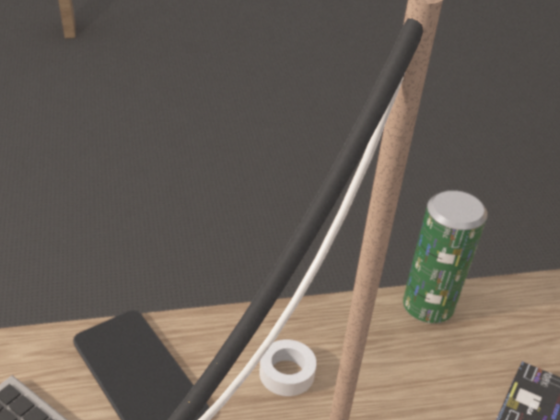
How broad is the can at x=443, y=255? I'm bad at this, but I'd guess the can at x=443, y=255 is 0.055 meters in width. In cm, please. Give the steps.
Distance ≈ 66.9 cm
Opposite edges: (417, 248), (469, 266)
Size in pixels = √((469 − 417)² + (266 − 248)²) = 55 px
Focal length ≈ 720 px
Actual size = distance × size in pixels ÷ focal length = 66.9 × 55 ÷ 720 = 5.1 cm
